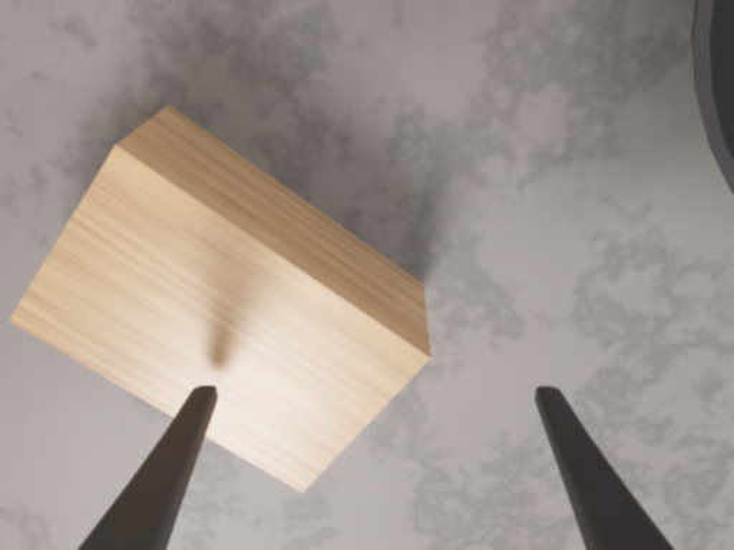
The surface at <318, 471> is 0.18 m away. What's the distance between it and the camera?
0.18 m
